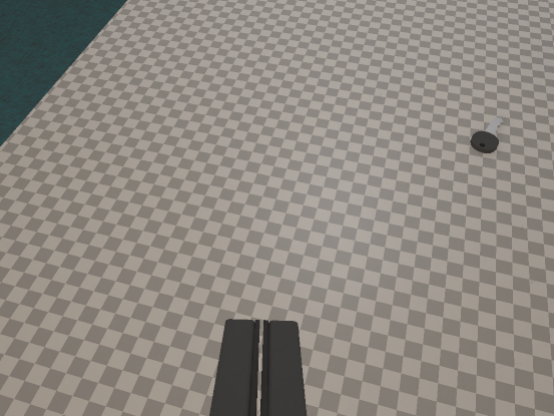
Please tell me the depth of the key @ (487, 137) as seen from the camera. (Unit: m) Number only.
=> 0.365
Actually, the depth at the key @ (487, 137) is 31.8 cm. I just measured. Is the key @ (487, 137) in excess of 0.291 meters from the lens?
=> yes
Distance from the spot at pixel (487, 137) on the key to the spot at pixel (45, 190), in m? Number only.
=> 0.281
